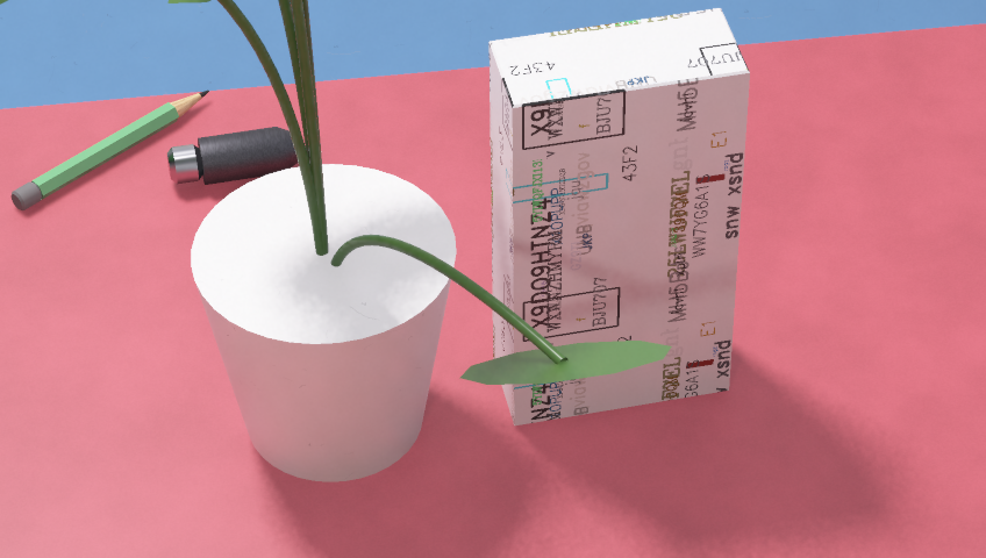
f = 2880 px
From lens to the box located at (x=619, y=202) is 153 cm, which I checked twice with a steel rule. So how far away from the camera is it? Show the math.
Depth: about 153.0 cm (from the question)
No estimate is needed, so the answer is 153.0 cm.
